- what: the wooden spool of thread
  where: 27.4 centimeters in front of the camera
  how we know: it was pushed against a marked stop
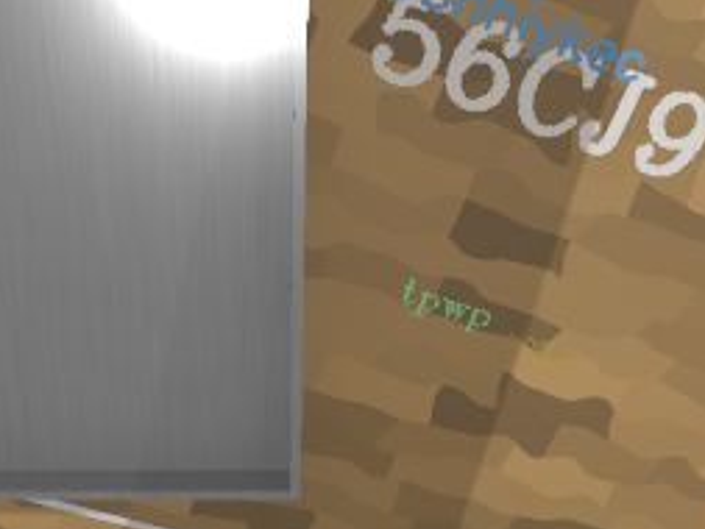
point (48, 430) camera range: 25.6 centimeters
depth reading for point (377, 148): 23.5 centimeters
